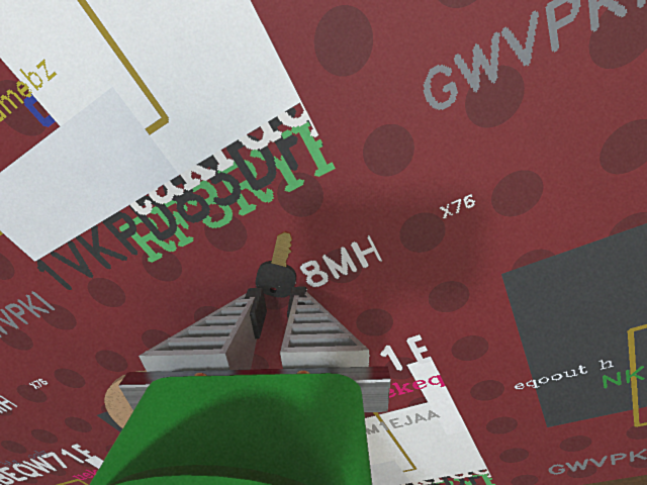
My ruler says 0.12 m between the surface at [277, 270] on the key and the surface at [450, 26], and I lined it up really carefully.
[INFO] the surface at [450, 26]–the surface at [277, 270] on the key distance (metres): 0.12
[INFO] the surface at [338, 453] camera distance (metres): 0.07
